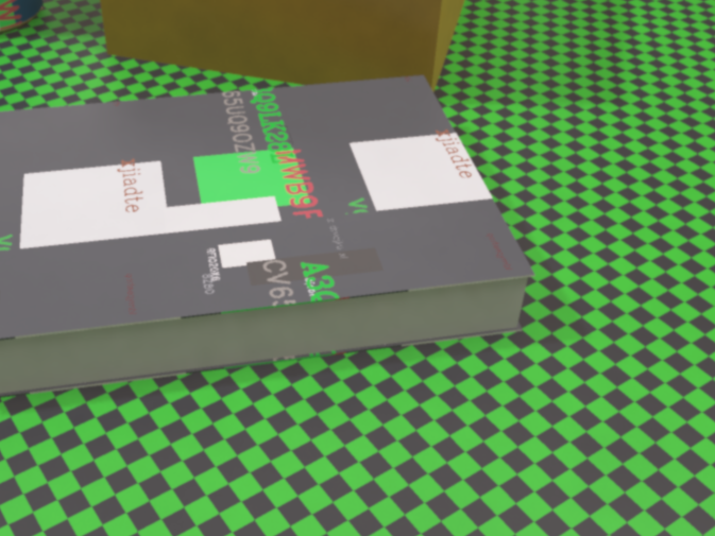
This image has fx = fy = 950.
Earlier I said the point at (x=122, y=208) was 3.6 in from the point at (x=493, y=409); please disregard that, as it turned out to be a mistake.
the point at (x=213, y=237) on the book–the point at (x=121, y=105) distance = 4.6 in.
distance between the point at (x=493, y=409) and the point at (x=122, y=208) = 7 in.
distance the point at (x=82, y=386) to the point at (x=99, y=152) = 4.8 in.
